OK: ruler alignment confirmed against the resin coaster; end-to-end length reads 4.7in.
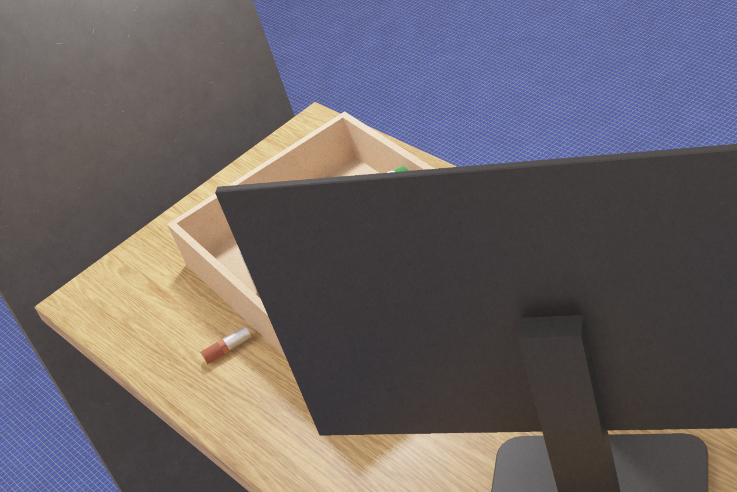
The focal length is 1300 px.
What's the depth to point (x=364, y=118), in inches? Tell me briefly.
The camera is separated from point (x=364, y=118) by 134.2in.
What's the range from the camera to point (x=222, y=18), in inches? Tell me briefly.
The depth at point (x=222, y=18) is 77.1in.
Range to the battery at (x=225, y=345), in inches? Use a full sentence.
The battery at (x=225, y=345) has a depth from the camera of 63.8in.
